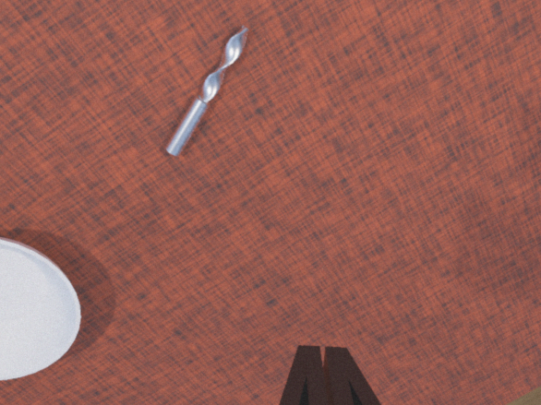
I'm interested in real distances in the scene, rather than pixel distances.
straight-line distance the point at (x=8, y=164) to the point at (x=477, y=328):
45 cm
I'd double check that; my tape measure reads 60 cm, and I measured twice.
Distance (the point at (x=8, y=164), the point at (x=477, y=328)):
60 cm
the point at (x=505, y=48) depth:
49 cm
